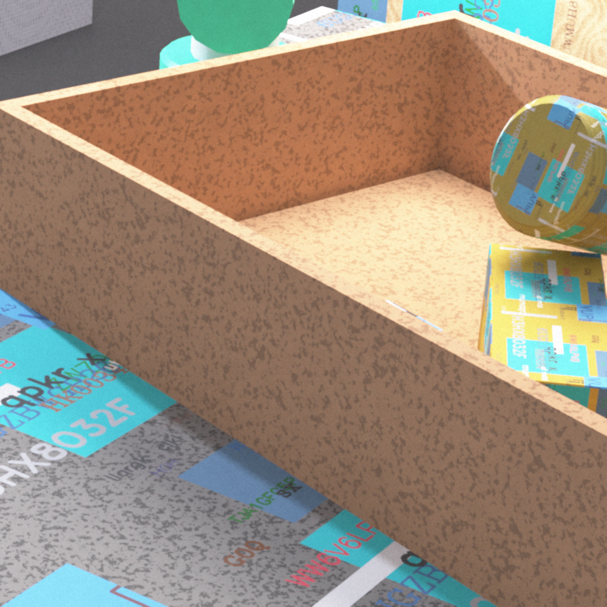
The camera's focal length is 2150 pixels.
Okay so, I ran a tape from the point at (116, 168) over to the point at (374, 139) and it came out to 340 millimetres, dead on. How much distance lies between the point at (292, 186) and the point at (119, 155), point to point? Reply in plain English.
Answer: It comes to 159 millimetres.
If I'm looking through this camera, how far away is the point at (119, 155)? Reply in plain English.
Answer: 1369 millimetres from the camera.
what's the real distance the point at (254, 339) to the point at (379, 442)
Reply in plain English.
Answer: Straight line: 103 millimetres.
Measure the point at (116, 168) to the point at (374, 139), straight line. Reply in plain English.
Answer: 340 millimetres
